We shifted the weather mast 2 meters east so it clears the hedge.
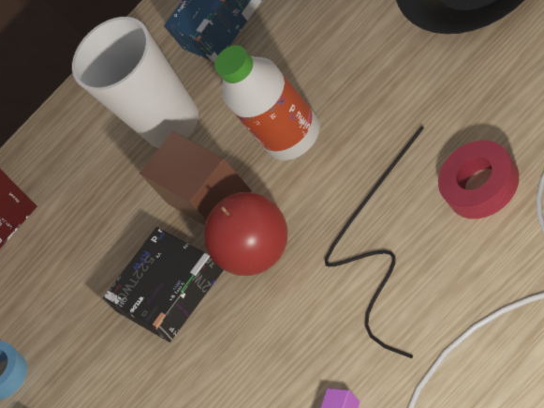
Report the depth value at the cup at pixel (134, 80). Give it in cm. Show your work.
Actual span ~ 6.6 cm
Opposite edges: (105, 105), (168, 65)
Apparent span = sqrt((168 - 105)**2 + (105 - 65)**2) = 75 px
Focal length ~ 2810 px
Depth = focal length * actual span / apparent span = 2810 * 6.6 / 75 = 247.3 cm
